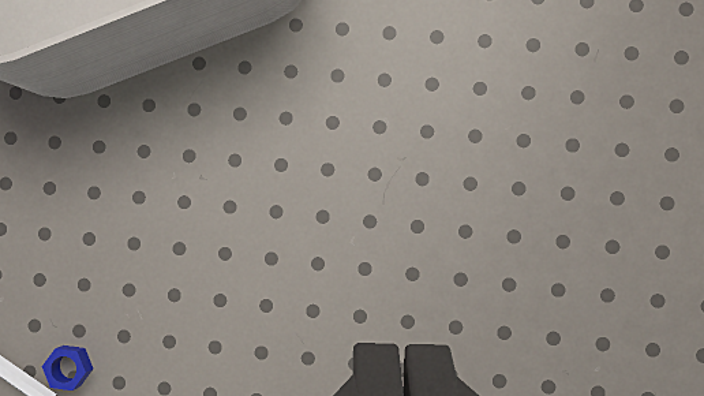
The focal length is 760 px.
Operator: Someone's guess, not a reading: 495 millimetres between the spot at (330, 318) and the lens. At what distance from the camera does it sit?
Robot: The distance between the lens and the spot at (330, 318) is 366 millimetres.
